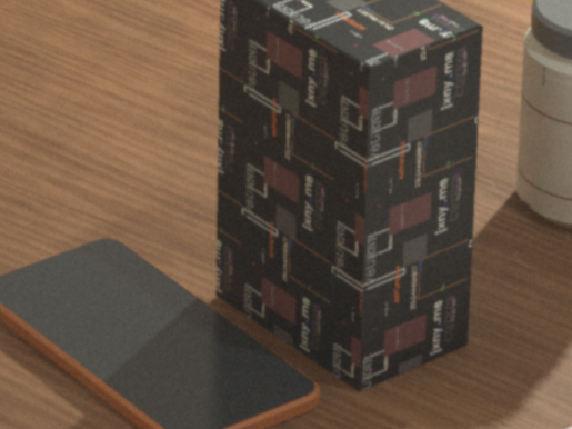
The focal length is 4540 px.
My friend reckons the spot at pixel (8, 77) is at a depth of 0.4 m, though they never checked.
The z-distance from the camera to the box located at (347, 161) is 1.9 m.
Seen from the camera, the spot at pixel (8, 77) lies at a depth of 2.18 m.
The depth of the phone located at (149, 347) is 1.96 m.
